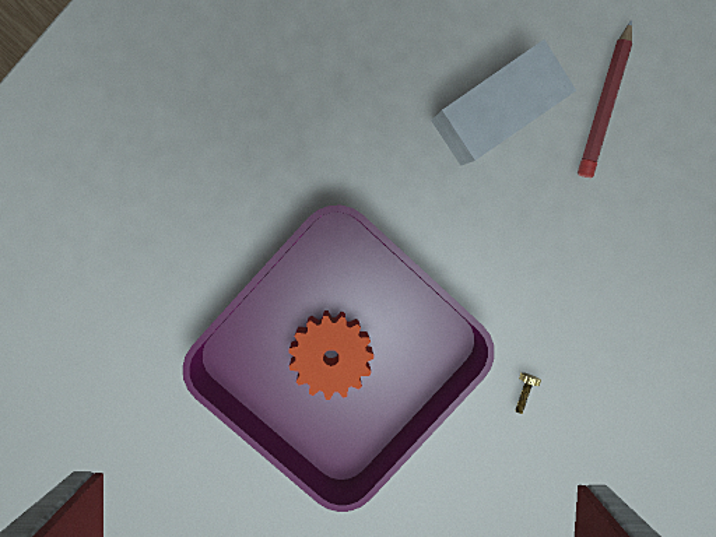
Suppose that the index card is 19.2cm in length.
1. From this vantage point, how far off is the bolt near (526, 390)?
40.7cm, roughly.
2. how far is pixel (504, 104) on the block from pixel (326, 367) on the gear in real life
Roughly 19.7cm in a straight line.
